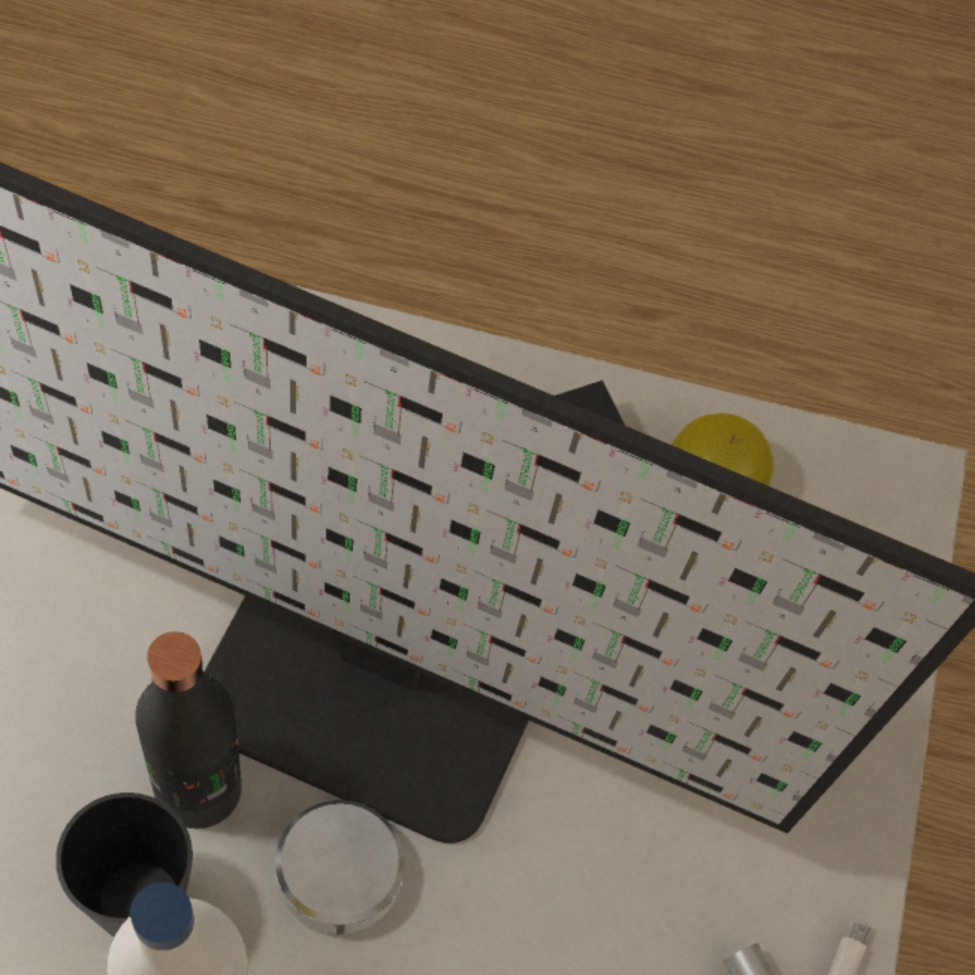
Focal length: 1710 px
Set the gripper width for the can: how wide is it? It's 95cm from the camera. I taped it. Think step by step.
Depth = 95.0 cm (your figure)
Opposite edges: (275, 867), (403, 867)
Size in pixels = 403 − 275 = 128 px
Real size = depth × size in pixels ÷ focal length = 95.0 × 128 ÷ 1710 = 7.1 cm
